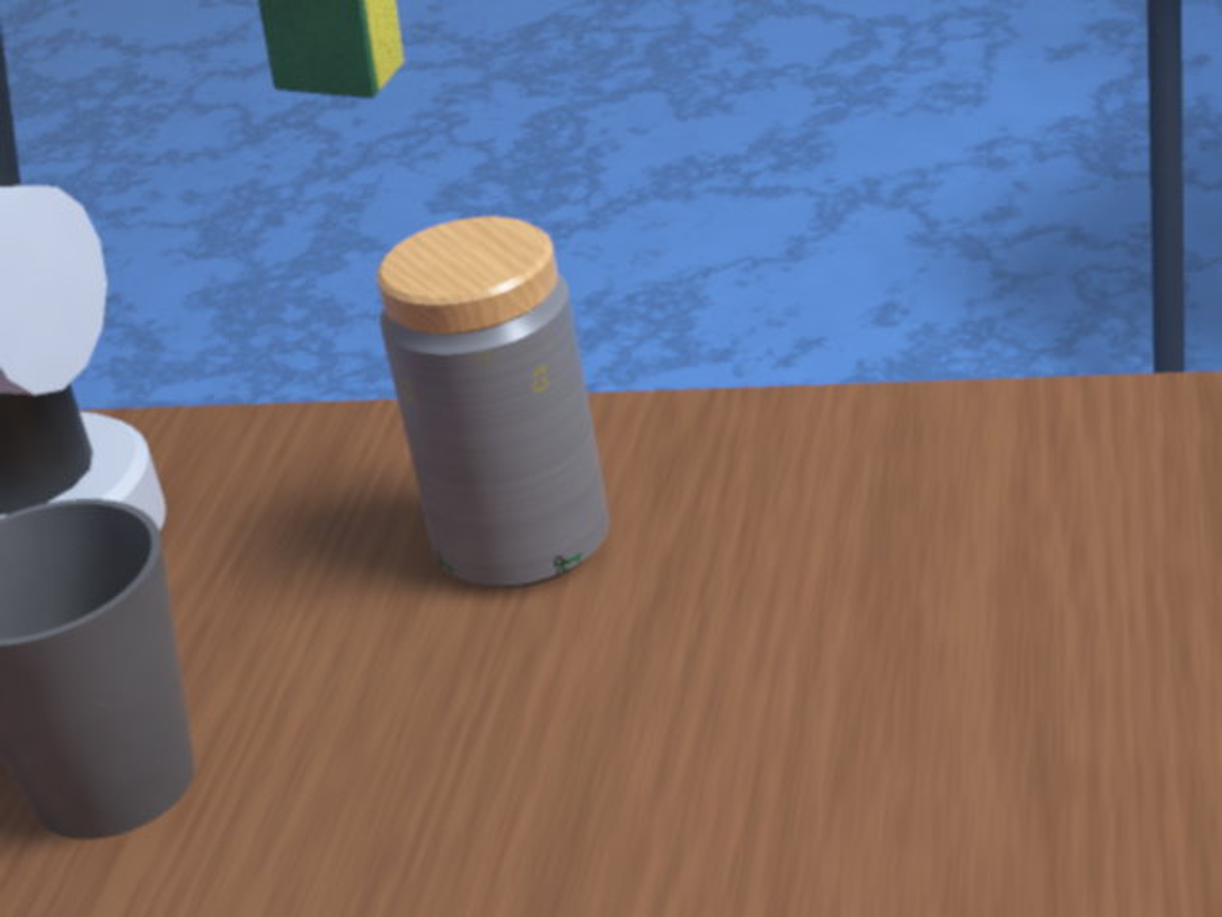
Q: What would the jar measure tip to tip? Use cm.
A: 13.5 cm
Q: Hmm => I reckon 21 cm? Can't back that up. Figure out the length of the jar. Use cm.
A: 13.5 cm
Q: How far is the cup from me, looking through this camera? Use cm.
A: 67.7 cm
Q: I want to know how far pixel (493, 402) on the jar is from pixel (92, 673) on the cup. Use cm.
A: 16.9 cm
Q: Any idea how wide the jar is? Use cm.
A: 6.6 cm
